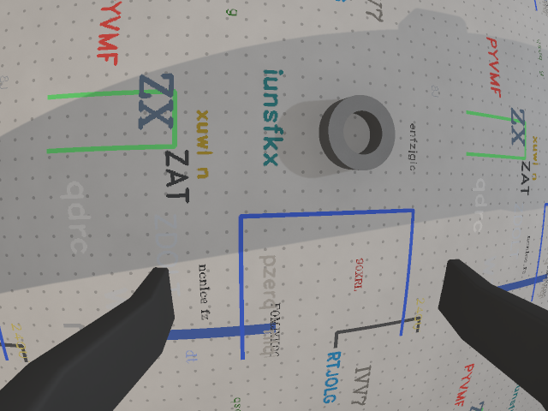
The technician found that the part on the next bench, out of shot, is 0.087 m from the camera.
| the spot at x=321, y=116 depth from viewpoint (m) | 0.268 |
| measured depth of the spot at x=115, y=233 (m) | 0.243 |
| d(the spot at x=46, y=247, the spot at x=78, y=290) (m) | 0.039 |
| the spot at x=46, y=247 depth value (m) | 0.231 |
